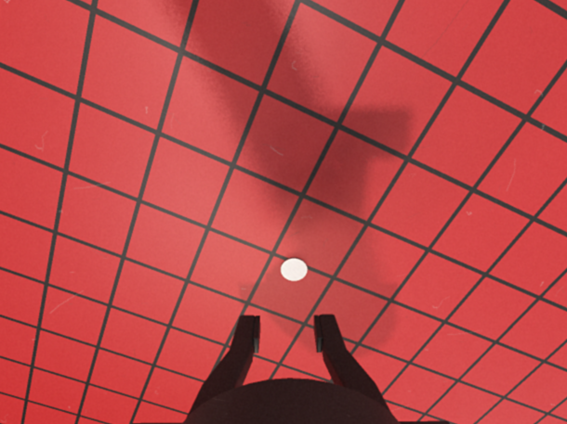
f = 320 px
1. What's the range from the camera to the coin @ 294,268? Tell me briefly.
Looks like 23.7 cm.
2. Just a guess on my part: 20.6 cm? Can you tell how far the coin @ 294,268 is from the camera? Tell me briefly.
Maybe 23.7 cm.
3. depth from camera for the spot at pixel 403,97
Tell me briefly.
It's roughly 19.1 cm from the lens.
